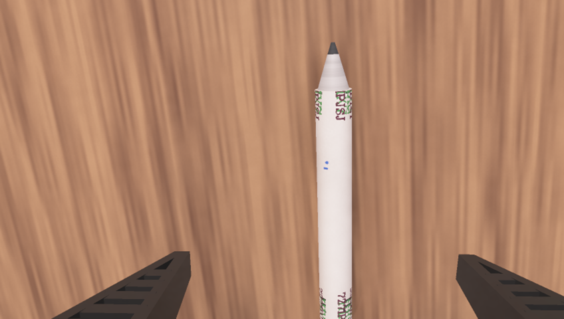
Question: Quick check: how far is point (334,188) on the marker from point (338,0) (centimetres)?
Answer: 8.1

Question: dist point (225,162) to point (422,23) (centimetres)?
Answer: 10.8

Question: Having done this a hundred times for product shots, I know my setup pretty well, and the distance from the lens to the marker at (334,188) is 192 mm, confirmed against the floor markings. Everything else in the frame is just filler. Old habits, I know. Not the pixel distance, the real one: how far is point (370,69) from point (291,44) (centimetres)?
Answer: 3.7

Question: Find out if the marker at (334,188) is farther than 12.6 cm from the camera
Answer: yes

